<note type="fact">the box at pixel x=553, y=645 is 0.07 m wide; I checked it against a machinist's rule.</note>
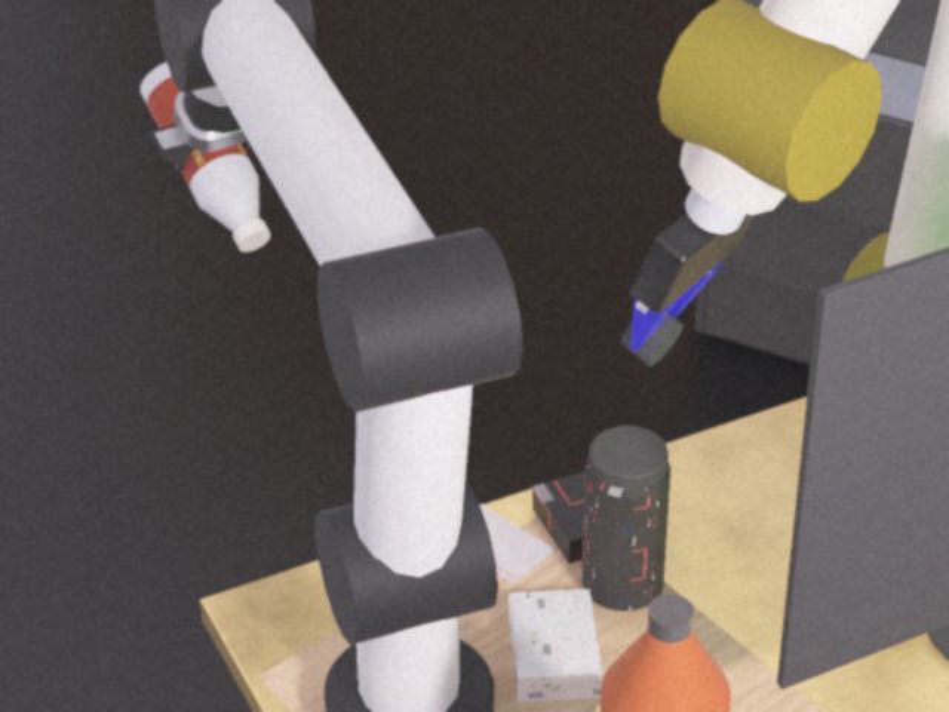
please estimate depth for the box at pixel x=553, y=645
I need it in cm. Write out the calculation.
Actual size ≈ 7.0 cm, as given
Edge pixels: (511, 647), (596, 643)
Size in pixels = sqrt((596 - 511)^2 + (647 - 643)^2) = 85 px
Focal length ≈ 2550 px
Distance = focal length * actual size / size in pixels = 2550 * 7.0 / 85 = 210.0 cm
